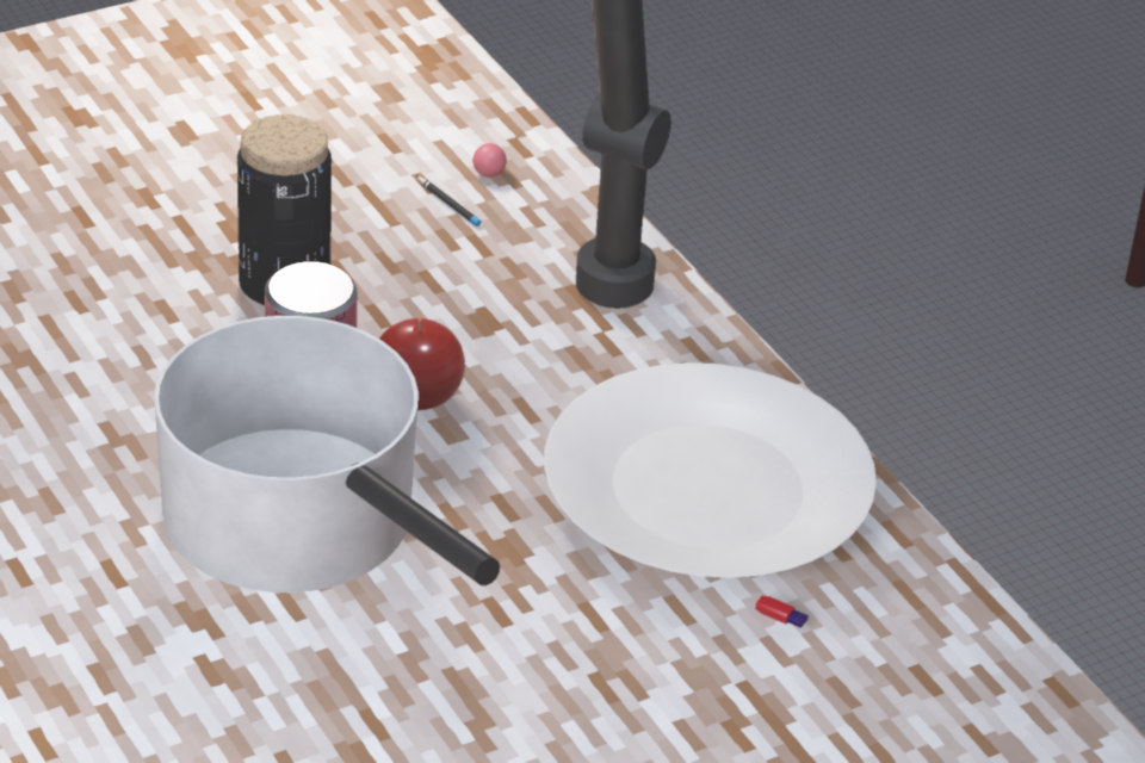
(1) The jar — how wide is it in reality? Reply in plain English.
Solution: It's about 0.08 meters across.
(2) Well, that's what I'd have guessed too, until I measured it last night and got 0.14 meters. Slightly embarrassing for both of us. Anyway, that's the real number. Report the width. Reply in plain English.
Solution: The answer is 0.14 meters.
